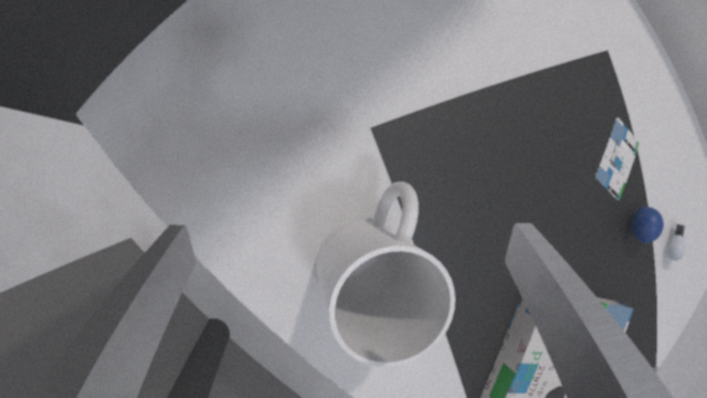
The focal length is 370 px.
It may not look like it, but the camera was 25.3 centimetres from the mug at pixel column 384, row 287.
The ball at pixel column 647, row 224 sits 26.6 centimetres from the camera.
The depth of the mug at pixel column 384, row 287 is 25.3 centimetres.
